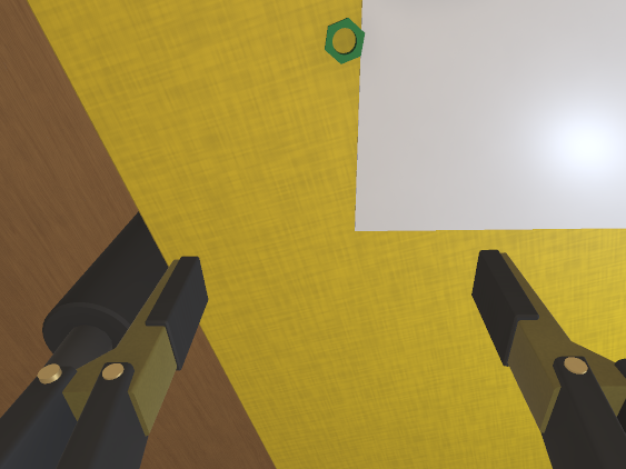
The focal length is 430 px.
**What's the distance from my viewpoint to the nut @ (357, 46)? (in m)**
0.299

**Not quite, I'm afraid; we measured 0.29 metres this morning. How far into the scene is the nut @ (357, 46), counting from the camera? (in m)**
0.29

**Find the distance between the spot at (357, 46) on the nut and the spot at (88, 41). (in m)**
0.186

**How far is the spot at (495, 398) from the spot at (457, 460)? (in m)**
0.11

